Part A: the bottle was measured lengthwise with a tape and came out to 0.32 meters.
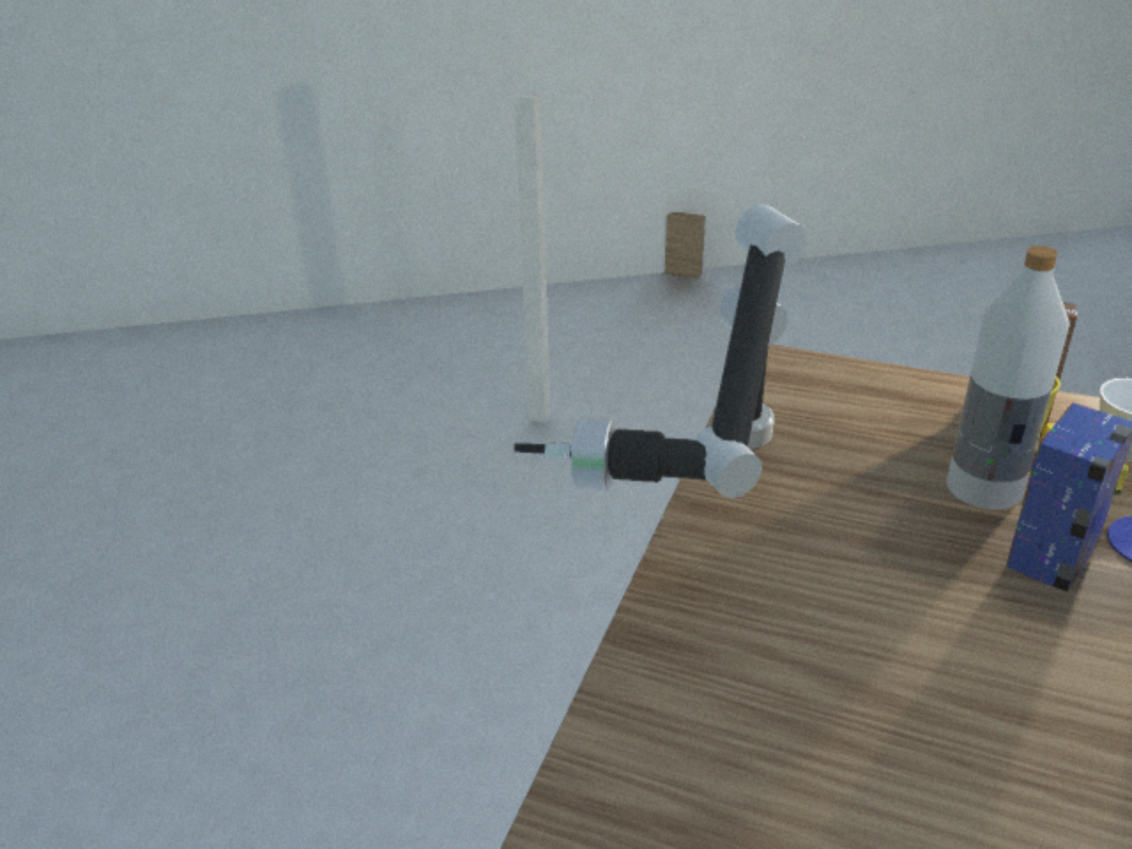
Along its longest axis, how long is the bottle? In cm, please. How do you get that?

True size = 32.0 cm, as given
So the length is 32.0 cm.
